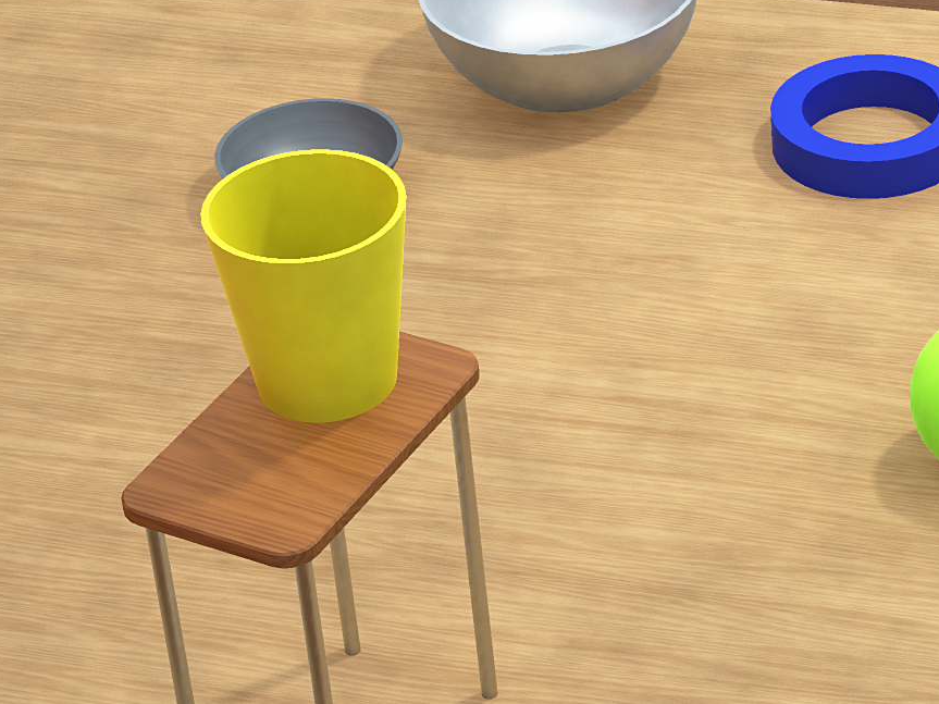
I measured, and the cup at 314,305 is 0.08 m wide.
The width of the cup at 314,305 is 0.08 m.
